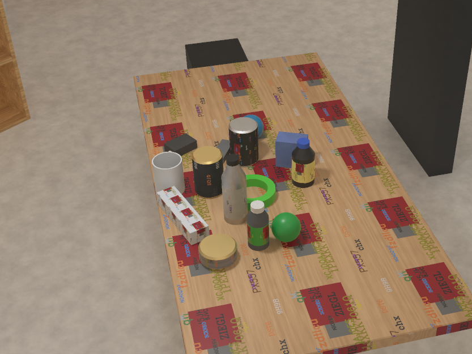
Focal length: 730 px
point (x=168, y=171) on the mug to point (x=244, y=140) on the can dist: 22 cm.
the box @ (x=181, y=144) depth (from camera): 193 cm.
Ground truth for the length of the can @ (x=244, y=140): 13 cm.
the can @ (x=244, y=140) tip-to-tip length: 13 cm.
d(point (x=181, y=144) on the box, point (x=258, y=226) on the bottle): 46 cm.
